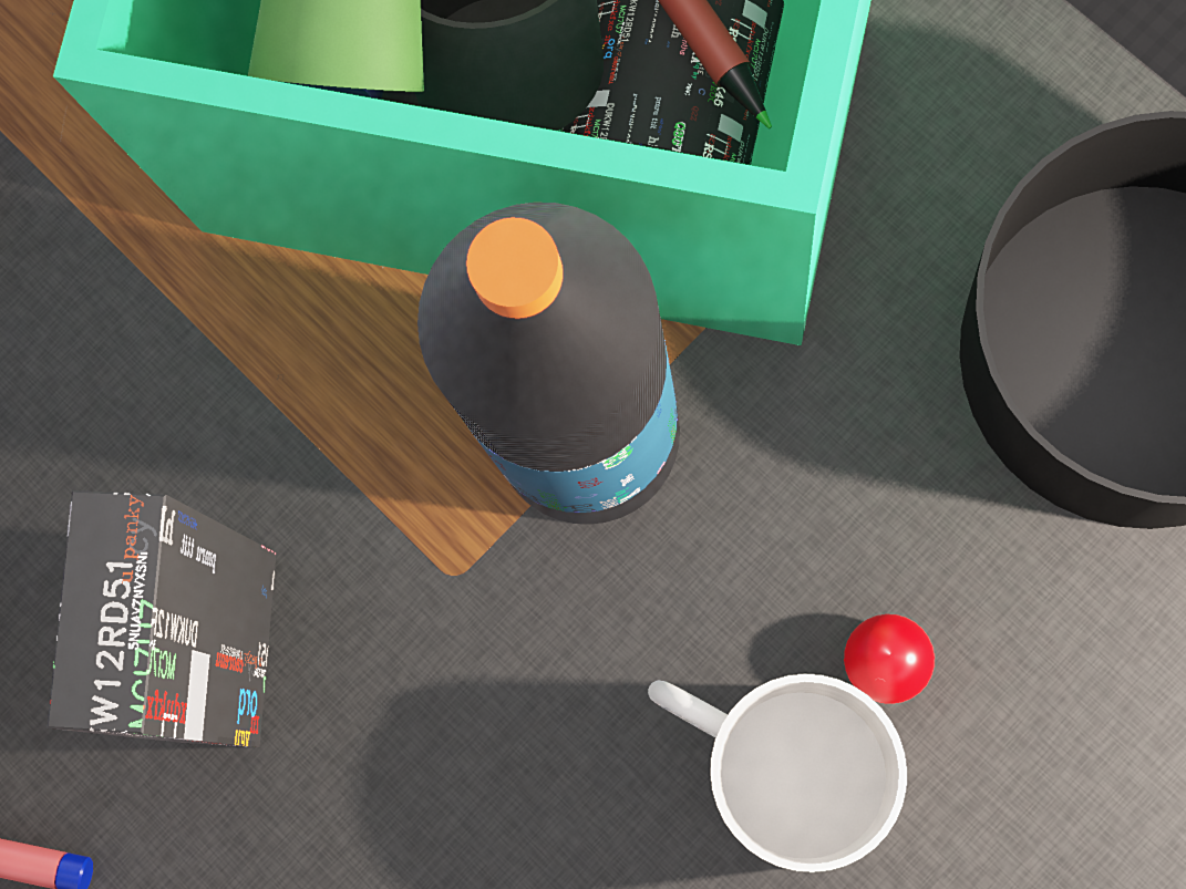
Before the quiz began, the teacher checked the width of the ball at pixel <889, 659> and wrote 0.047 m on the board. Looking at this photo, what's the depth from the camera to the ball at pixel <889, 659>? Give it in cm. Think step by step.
Physical size: about 4.7 cm (from the question)
Opposite edges: (857, 627), (921, 690)
Apparent size = sqrt((921 - 857)^2 + (690 - 627)^2) = 90 px
Focal length: about 2020 px
Depth = focal length * physical size / apparent size = 2020 * 4.7 / 90 = 105.5 cm
